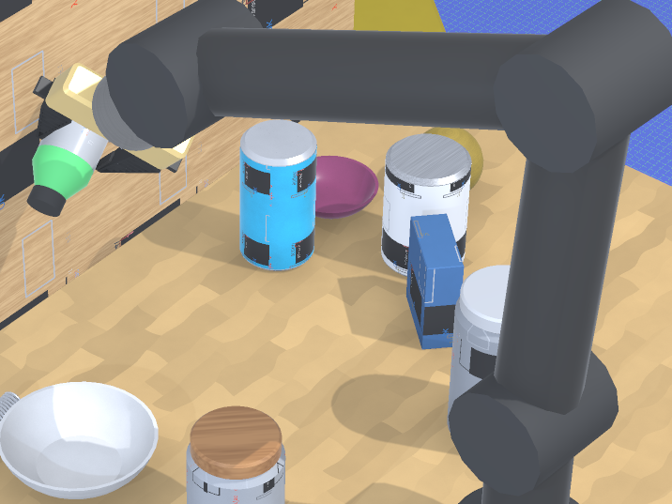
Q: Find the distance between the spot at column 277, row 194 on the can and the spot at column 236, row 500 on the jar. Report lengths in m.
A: approximately 0.4 meters
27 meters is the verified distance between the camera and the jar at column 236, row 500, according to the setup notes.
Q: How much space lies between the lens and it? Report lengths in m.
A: I think there's been a mix-up: it looks like 1.89 meters, not 27 meters.
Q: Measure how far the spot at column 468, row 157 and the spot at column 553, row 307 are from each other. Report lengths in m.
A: approximately 0.45 meters
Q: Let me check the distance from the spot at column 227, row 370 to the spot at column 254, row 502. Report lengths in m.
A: approximately 0.28 meters
